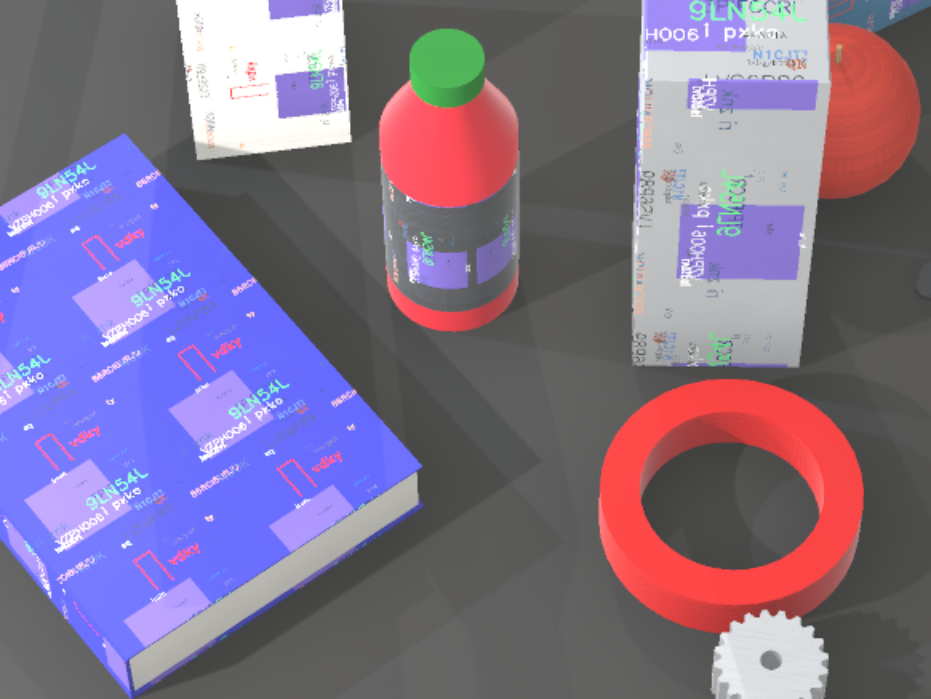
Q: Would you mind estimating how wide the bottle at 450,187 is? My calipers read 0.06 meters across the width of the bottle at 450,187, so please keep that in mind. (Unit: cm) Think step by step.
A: Real size ≈ 6.0 cm (as stated)
No estimate is needed, so the answer is 6.0 cm.
